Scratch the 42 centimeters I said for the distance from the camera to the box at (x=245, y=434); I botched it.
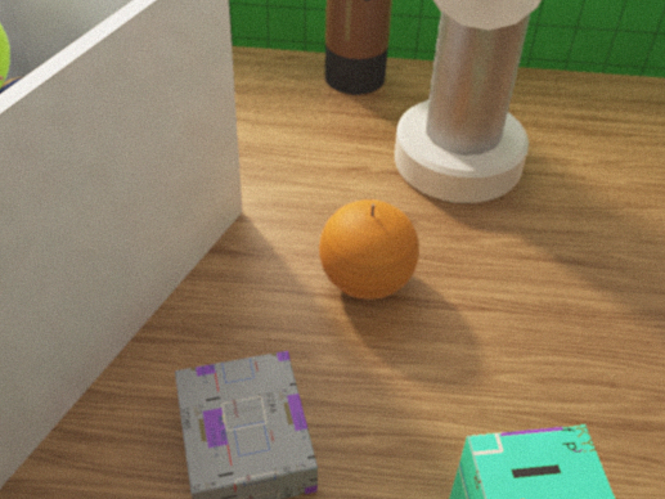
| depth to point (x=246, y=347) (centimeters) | 55 |
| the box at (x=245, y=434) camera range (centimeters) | 47 |
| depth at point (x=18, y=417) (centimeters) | 46 |
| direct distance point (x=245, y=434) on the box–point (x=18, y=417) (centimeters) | 13 |
